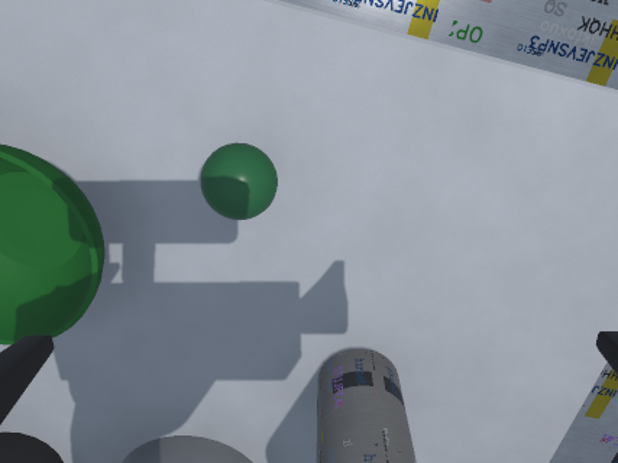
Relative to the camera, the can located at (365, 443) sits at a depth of 25.2 cm.
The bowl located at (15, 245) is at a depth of 30.4 cm.
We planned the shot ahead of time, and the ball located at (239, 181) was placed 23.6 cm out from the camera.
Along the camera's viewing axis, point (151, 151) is 26.9 cm out.
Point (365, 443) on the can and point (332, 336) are 8.1 cm apart.
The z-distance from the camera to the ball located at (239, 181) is 23.6 cm.
